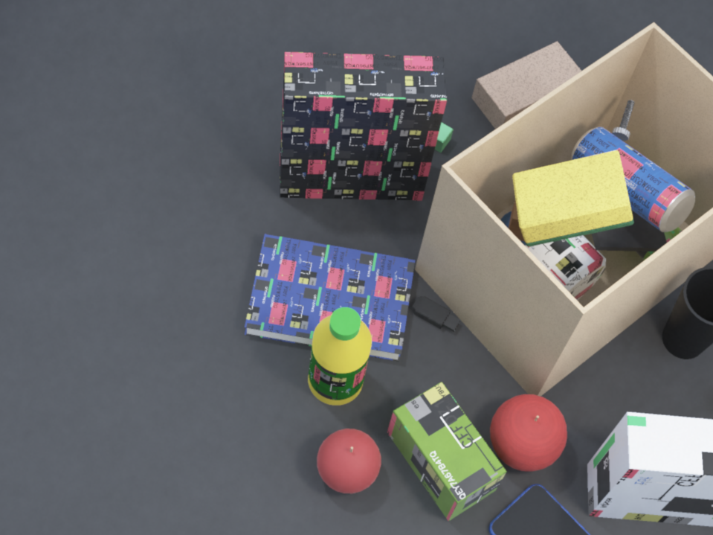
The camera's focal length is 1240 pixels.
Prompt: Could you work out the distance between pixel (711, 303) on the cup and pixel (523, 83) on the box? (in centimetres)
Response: 34.6

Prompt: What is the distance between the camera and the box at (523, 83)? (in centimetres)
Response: 148.8

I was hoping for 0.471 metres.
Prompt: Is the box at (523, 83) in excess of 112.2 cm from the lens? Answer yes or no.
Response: yes

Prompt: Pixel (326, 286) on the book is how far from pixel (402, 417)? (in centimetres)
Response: 18.9

